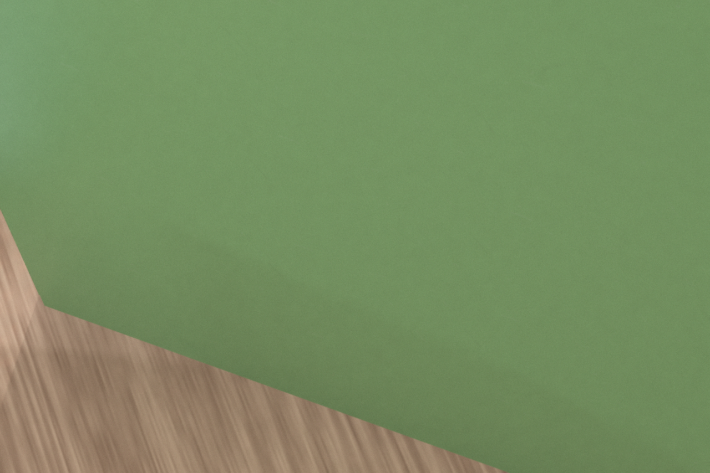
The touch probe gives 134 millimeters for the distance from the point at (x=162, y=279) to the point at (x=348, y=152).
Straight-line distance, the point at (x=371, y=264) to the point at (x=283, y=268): 34 millimeters.
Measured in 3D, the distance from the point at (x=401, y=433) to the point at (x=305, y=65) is 210 millimeters.
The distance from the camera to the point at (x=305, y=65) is 394 millimeters.
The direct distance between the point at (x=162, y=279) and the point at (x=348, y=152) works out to 134 millimeters.
